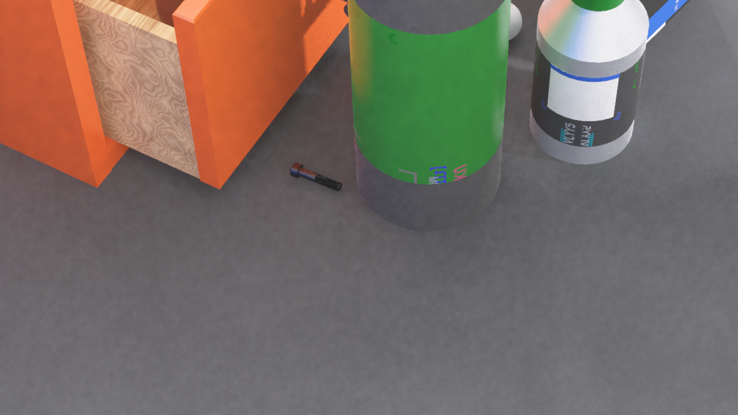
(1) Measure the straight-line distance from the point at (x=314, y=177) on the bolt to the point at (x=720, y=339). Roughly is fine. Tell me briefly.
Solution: Just about 22 centimeters.
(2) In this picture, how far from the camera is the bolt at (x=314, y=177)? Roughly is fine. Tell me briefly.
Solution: About 91 centimeters from the camera.
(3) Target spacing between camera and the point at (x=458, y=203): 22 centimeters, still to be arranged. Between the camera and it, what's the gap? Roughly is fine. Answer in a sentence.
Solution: It's about 88 centimeters away.
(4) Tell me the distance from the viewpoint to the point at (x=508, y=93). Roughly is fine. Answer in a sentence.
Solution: The point at (x=508, y=93) sits about 95 centimeters away.
